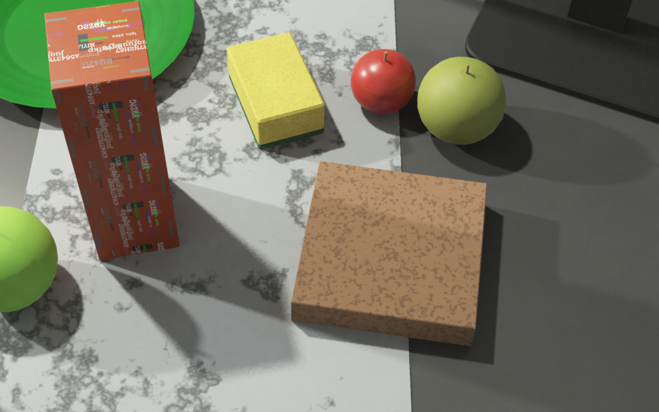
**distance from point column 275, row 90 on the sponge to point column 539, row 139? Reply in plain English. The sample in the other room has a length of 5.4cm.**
Roughly 24.6cm.

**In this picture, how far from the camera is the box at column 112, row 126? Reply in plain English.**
It's roughly 75.6cm from the lens.

